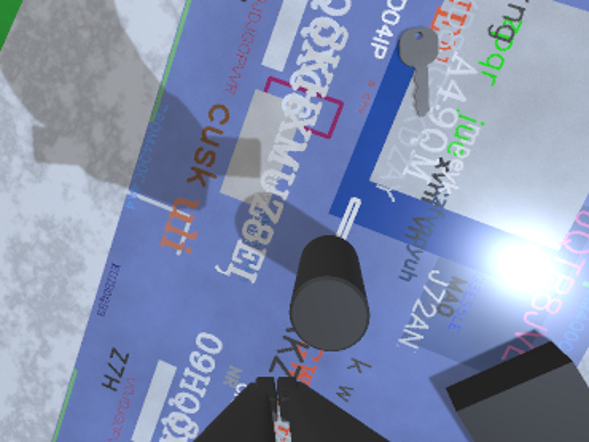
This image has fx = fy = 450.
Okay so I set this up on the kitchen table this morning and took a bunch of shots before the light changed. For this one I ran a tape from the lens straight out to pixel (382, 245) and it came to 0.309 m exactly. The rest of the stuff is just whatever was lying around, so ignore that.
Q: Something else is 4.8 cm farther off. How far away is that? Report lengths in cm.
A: 35.7 cm
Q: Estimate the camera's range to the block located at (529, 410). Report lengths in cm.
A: approx. 29.6 cm
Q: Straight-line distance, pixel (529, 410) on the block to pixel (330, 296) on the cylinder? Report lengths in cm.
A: approx. 16.1 cm
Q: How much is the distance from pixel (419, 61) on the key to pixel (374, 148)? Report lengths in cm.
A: approx. 5.9 cm
